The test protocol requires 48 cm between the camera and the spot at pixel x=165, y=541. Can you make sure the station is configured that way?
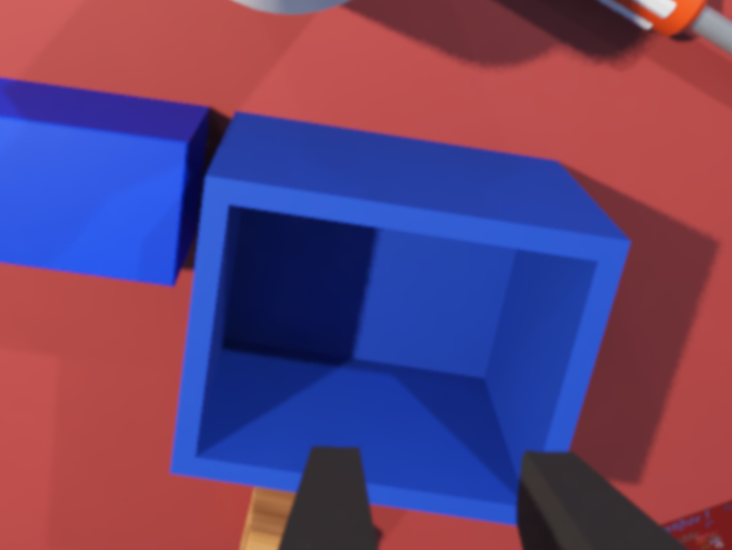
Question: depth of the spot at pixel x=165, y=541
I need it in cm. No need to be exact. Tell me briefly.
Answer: It's about 39 cm away.

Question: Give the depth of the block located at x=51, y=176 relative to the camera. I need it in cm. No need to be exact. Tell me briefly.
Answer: Estimated at 27 cm.

